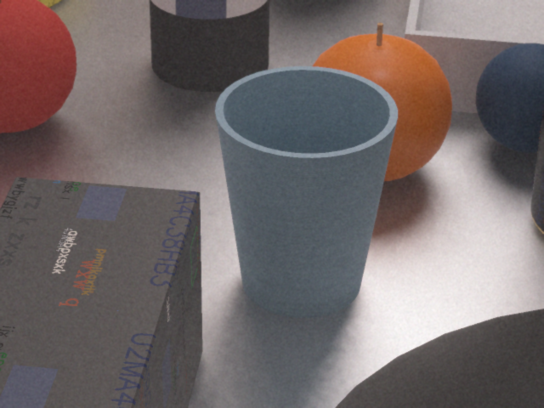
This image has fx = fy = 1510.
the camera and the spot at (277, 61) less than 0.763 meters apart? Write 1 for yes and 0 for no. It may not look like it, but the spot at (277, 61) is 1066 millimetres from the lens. 0
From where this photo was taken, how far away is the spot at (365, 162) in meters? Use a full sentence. The depth of the spot at (365, 162) is 0.763 meters.
